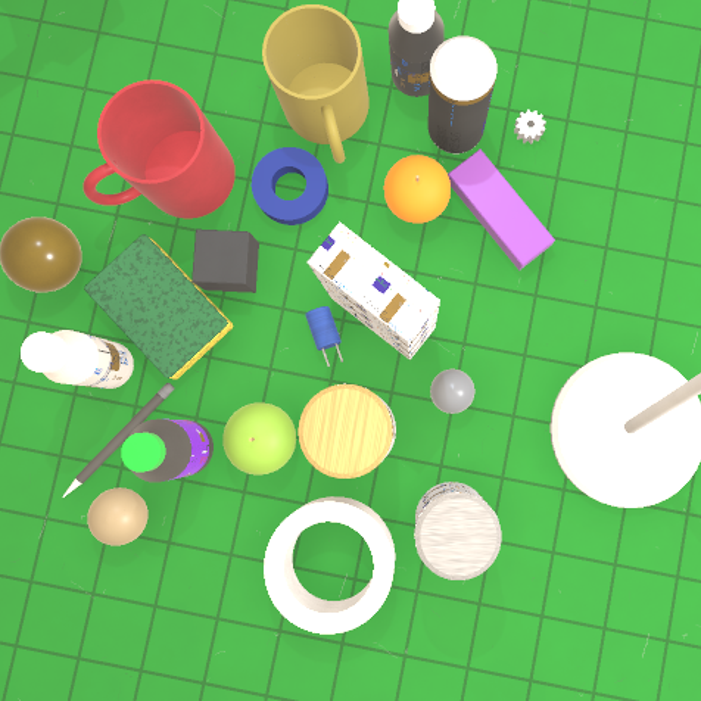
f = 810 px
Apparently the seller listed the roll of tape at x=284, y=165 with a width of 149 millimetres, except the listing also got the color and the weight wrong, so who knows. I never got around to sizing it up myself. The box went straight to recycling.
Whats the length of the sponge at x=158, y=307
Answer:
The overall length of the sponge at x=158, y=307 works out to 117 millimetres.
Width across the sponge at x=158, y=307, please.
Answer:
The span of the sponge at x=158, y=307 from edge to edge is 75 millimetres.
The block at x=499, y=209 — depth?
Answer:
The camera sees the block at x=499, y=209 at a depth of 737 millimetres.
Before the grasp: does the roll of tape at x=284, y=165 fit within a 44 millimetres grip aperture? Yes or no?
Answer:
no
